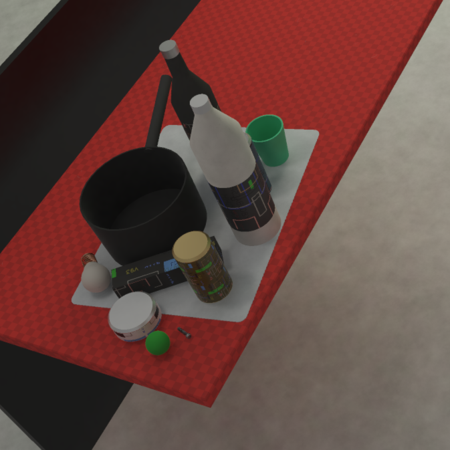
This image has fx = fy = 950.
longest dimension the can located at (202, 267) 0.13 metres
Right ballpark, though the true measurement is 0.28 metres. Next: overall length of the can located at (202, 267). 0.28 metres
